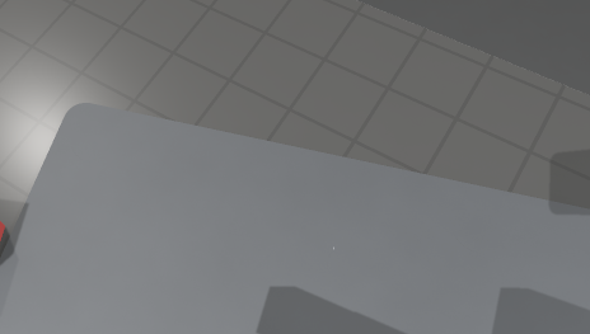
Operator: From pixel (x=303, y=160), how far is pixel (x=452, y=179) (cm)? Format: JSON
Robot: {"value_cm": 7.9}
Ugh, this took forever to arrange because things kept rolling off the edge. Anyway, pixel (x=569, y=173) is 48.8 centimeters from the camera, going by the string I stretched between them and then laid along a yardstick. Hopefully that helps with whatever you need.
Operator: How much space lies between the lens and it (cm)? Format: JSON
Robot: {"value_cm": 48.8}
